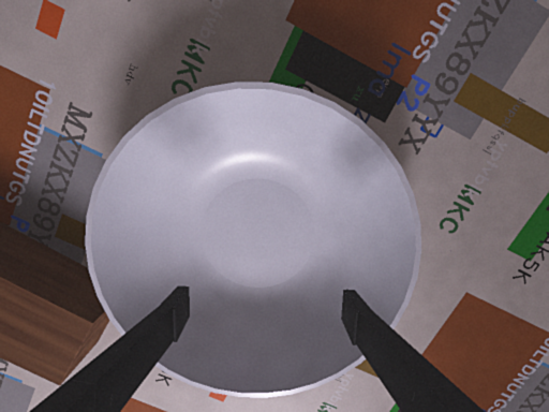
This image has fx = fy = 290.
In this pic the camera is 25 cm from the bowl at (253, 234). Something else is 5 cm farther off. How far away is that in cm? 30 cm
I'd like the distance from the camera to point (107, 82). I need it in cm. 22.7 cm
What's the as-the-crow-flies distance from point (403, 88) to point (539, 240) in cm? 18.2 cm
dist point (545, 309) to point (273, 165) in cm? 28.6 cm
